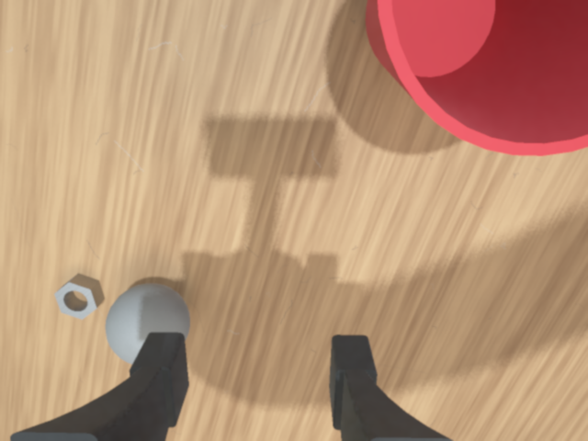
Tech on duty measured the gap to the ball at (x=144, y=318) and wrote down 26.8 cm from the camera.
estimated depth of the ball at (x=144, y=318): 26.8 cm
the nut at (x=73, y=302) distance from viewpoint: 31.3 cm
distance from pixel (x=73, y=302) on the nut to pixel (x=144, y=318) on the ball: 8.1 cm
